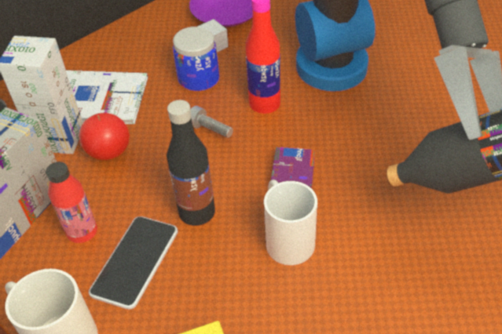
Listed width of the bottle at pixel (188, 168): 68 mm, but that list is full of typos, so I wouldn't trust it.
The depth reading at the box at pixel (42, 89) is 1025 mm.
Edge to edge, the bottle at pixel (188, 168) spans 57 mm.
